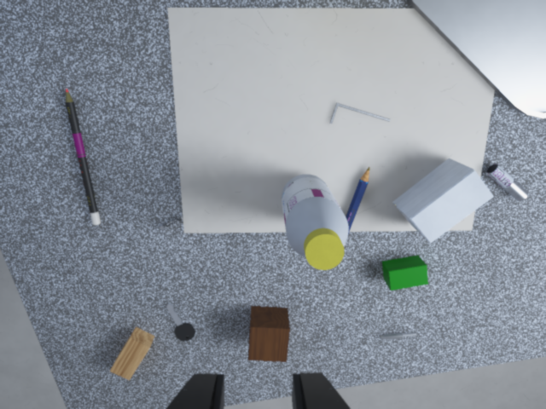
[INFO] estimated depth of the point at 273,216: 449 mm
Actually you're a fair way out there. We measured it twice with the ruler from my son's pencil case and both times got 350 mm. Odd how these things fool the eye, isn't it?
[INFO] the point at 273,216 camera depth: 350 mm
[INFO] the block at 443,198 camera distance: 303 mm
